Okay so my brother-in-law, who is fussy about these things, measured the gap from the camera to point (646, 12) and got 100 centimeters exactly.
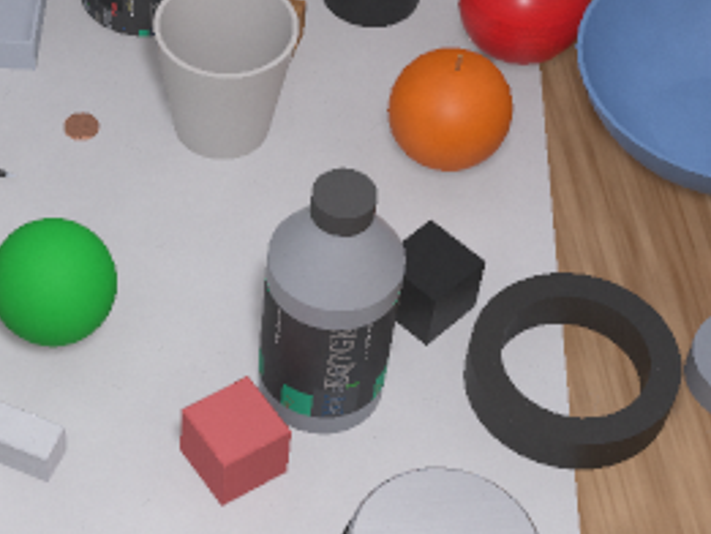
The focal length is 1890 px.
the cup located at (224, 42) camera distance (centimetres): 95.6
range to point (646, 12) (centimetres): 100
